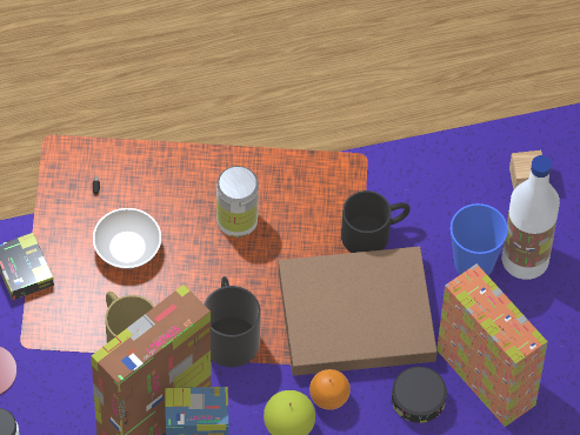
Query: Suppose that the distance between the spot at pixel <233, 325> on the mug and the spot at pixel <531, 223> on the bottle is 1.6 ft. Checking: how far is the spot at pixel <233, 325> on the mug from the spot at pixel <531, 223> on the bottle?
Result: 1.6 ft
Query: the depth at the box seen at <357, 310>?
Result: about 16.7 ft
